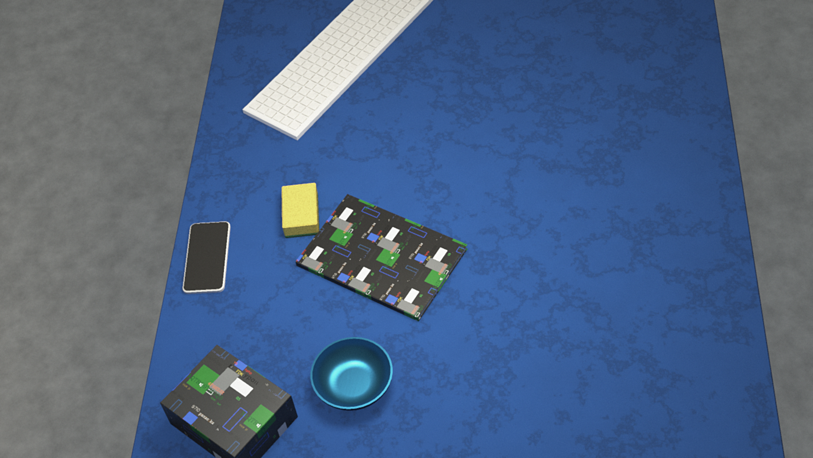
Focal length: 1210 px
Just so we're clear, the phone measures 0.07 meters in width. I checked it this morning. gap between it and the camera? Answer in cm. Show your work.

True size = 7.0 cm, as given
Edges: (186, 255), (226, 259)
Size in pixels = √((226 - 186)² + (259 - 255)²) = 40 px
Depth = focal length × true size / size in pixels = 1210 × 7.0 / 40 = 211.8 cm
